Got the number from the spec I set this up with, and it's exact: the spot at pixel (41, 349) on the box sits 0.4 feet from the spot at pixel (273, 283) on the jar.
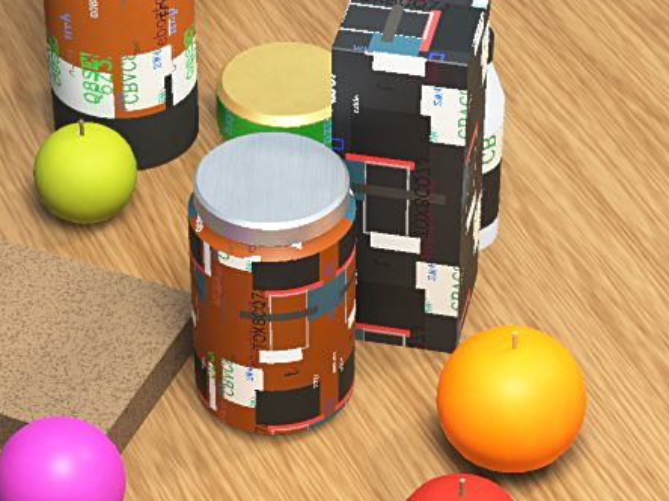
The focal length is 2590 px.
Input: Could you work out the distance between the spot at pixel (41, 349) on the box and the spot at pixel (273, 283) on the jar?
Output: 0.4 feet
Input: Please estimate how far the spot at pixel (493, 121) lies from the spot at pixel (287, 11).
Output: 0.7 feet
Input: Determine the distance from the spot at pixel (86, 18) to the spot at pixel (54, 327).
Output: 0.5 feet
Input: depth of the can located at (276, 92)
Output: 4 feet
